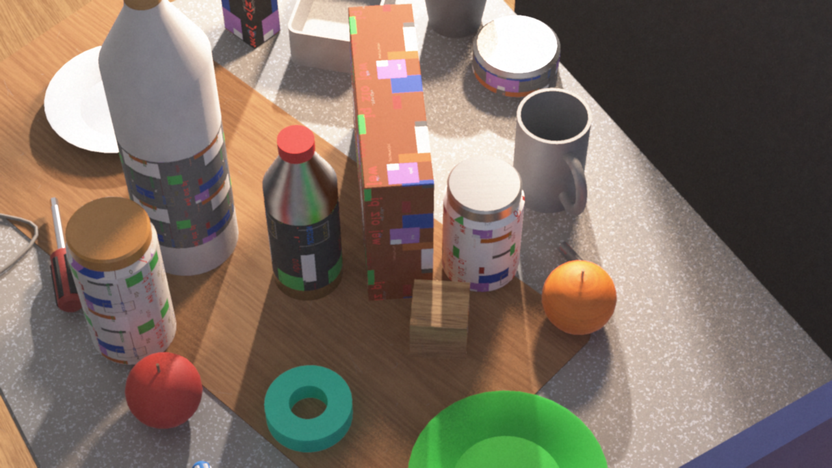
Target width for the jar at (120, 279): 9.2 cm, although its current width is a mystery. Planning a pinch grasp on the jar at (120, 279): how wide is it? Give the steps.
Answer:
Distance from the camera ~ 121.6 cm
Opposite edges: (78, 293), (163, 267)
Span in the image = sqrt((163 - 78)**2 + (293 - 267)**2) = 89 px
Focal length ~ 1520 px
True span = distance from the camera * span in the image / focal length = 121.6 * 89 / 1520 = 7.1 cm
